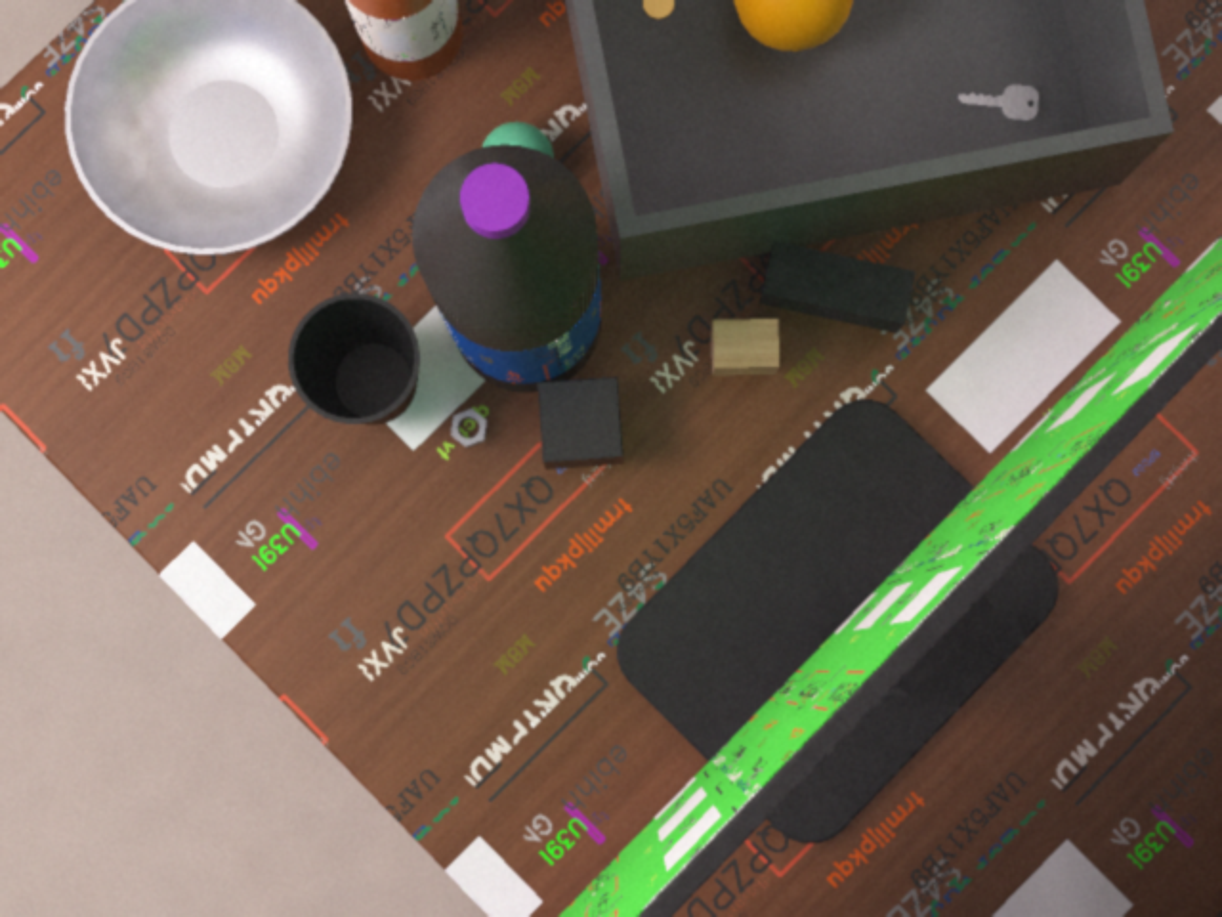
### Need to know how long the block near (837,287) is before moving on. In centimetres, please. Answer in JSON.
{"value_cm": 8.3}

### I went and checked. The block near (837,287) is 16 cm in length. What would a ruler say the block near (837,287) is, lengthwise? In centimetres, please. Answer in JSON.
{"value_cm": 16}

